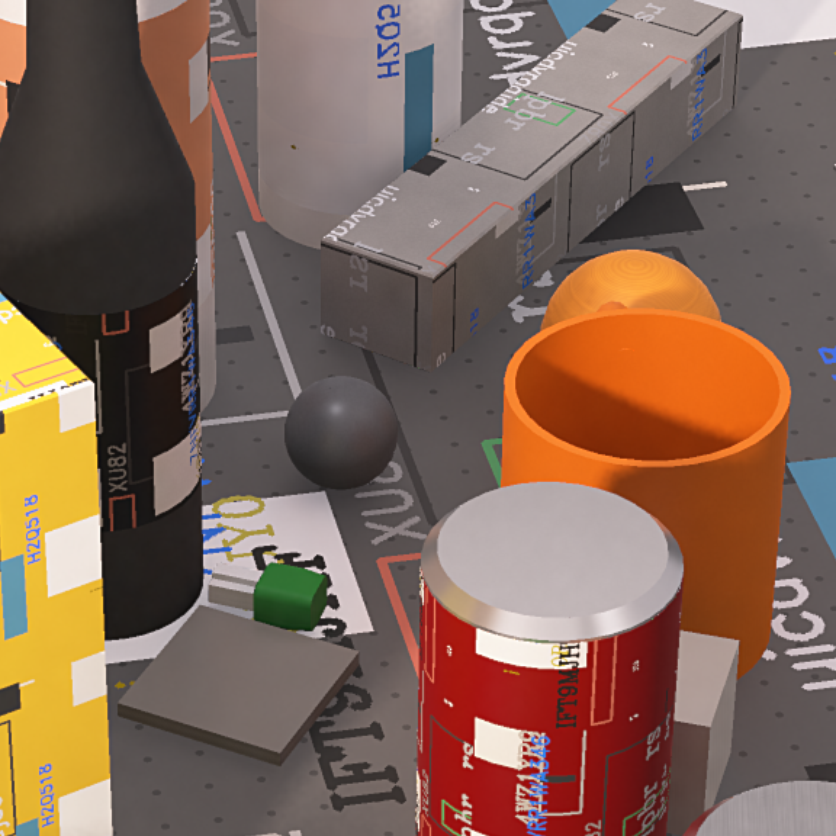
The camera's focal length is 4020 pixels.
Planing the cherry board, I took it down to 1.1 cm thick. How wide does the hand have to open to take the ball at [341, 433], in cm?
3.4 cm
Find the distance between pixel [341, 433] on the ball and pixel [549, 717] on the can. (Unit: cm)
23.6 cm
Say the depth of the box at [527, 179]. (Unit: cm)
131.9 cm
